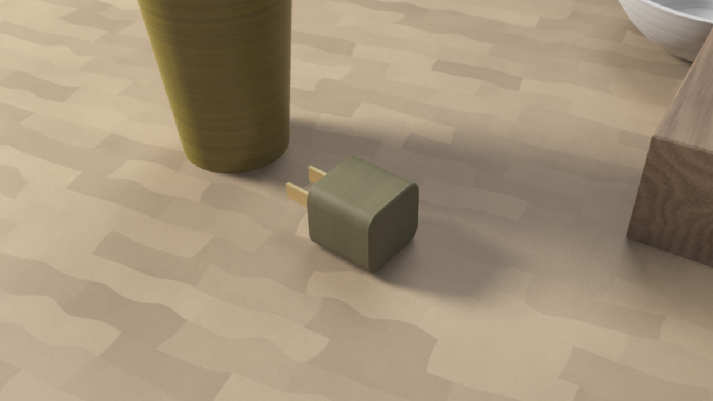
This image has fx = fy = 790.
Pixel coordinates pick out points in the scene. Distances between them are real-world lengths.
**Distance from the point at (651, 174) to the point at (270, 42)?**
14.4 cm

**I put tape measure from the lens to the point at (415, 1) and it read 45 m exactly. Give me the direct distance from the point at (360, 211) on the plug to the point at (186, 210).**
8.1 cm

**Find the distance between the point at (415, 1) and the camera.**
That 45 m doesn't fit this picture. I'd estimate 44.9 cm.

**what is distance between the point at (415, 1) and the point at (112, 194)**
21.6 cm

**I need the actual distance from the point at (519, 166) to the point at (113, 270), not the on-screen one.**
16.5 cm

